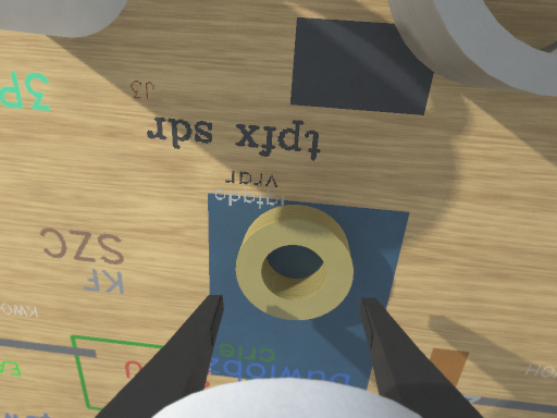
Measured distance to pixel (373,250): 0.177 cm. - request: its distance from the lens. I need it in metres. Roughly 0.177m. The 0.177 cm figure must have the wrong number or unit.
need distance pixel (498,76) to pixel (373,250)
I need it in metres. Approx. 0.101m
